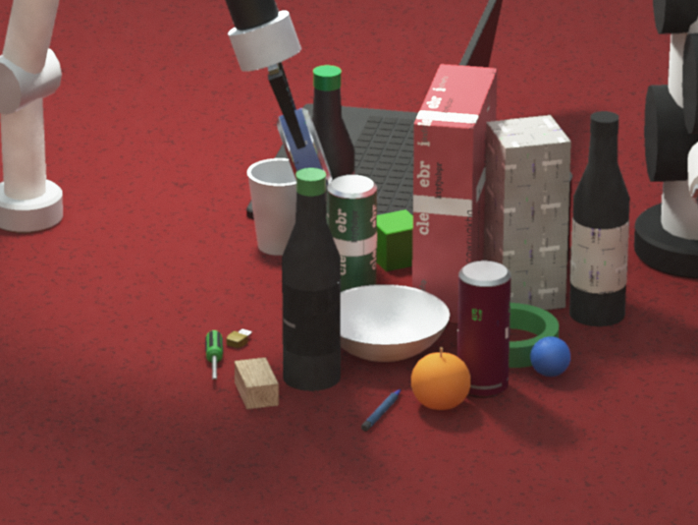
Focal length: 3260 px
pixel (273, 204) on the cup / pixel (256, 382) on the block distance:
0.34 metres
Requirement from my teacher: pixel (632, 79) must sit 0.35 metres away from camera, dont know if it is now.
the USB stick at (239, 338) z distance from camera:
3.44 metres
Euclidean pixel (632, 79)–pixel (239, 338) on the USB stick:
0.86 metres
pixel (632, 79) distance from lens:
4.09 metres
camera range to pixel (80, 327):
3.48 metres
